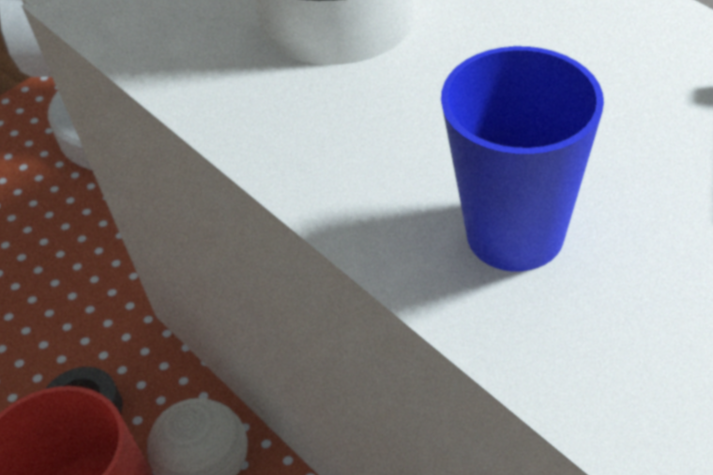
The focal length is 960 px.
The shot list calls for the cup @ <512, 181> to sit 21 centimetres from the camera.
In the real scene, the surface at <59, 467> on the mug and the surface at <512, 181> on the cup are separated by 47.3 centimetres, point to point.
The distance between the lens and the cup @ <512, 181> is 38.1 centimetres.
